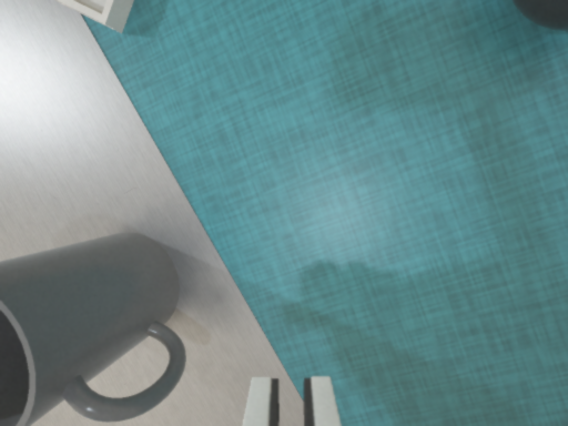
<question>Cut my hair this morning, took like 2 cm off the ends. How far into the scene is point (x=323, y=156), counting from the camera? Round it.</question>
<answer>Roughly 22 cm.</answer>
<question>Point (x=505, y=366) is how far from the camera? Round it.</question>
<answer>21 cm or so.</answer>
